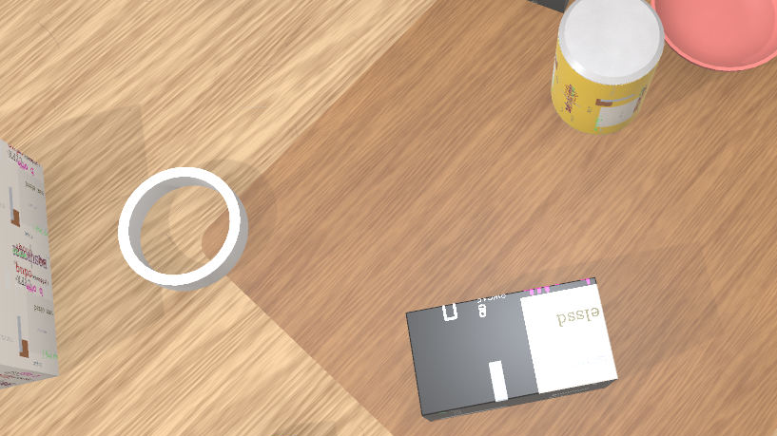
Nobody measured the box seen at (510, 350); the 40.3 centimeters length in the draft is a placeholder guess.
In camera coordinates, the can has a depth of 63.6 centimeters.
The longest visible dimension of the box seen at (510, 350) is 12.8 centimeters.
